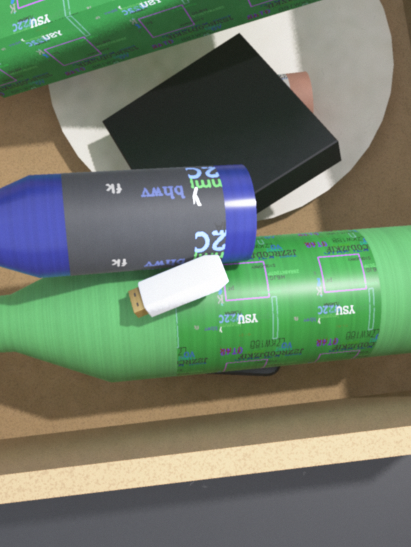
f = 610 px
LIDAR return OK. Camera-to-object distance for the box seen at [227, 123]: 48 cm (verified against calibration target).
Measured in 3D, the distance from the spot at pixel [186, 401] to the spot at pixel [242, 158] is 22.4 cm.
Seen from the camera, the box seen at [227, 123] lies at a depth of 48 cm.
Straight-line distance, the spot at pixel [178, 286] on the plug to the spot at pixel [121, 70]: 31.9 cm.
